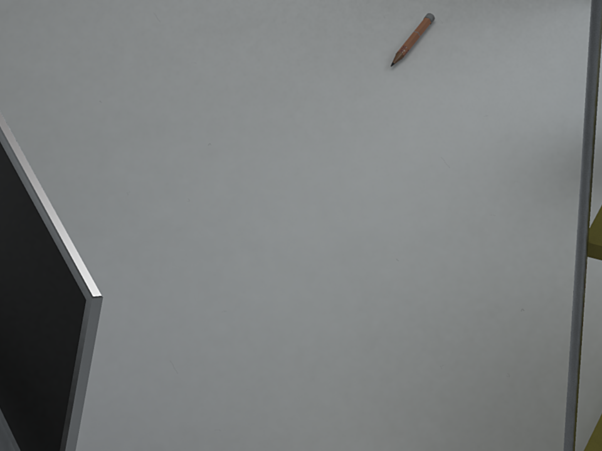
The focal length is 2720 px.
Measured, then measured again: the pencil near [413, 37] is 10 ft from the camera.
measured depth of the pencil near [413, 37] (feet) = 10
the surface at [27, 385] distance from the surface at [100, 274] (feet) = 1
